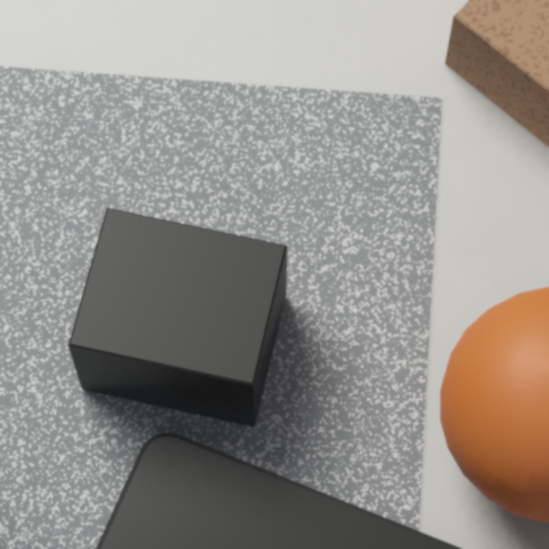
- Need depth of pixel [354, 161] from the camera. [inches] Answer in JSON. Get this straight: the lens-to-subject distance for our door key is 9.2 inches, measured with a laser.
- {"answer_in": 29.4}
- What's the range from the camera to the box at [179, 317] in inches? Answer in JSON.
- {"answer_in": 26.3}
